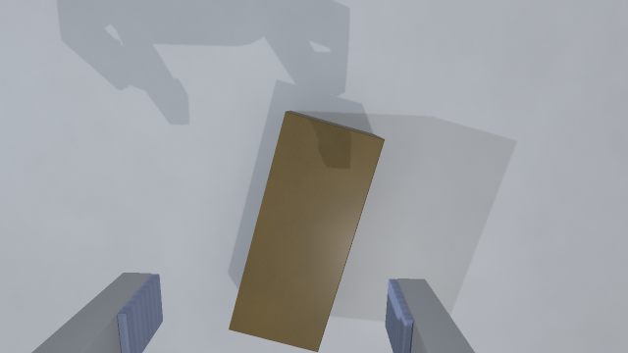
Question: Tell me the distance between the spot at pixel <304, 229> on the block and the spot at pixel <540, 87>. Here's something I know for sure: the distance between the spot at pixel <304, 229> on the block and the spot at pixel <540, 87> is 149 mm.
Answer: 149 mm.

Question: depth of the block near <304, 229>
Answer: 180 mm.

